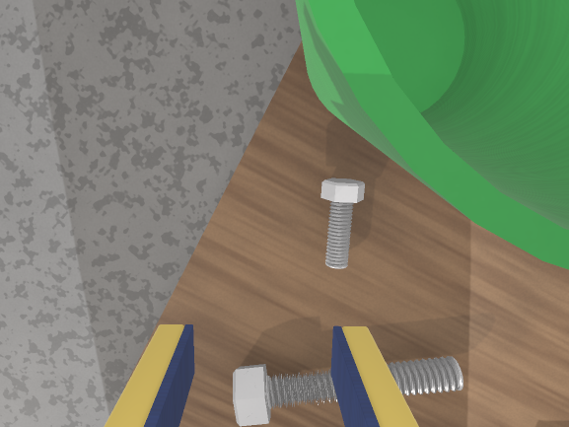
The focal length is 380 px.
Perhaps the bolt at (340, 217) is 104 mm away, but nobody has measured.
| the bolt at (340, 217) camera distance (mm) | 129 |
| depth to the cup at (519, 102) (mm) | 91 |
